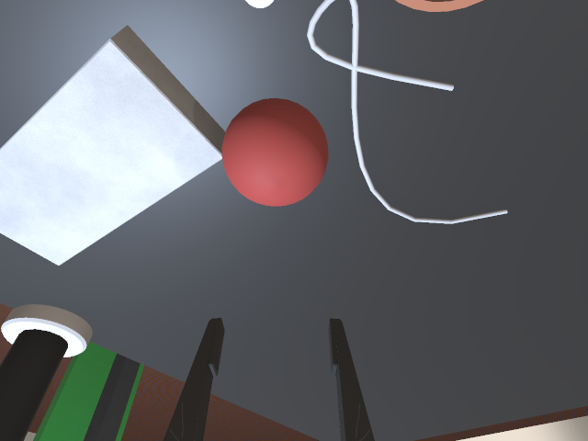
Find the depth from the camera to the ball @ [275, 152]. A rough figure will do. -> 0.19 m
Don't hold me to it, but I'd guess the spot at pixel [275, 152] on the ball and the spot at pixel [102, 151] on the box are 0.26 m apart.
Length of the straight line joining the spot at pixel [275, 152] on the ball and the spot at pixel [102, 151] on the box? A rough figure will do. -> 0.12 m
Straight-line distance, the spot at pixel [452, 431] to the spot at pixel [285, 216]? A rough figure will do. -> 0.66 m
